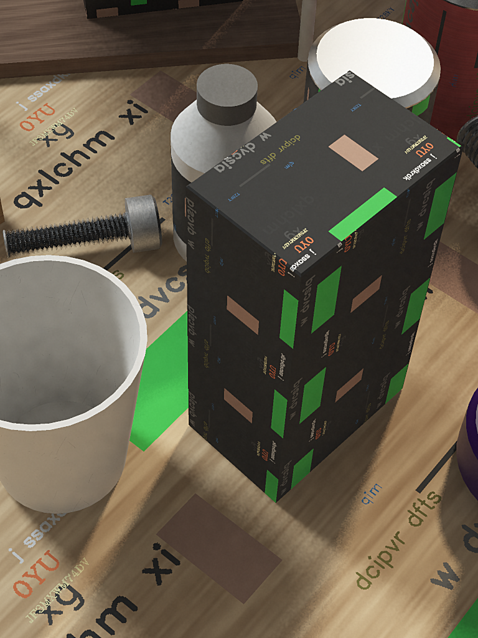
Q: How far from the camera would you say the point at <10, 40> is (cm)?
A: 76.5 centimetres.
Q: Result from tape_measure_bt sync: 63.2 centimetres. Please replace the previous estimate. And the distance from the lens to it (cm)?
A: 63.2 centimetres.
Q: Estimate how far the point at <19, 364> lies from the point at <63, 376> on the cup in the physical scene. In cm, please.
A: 2.1 centimetres.
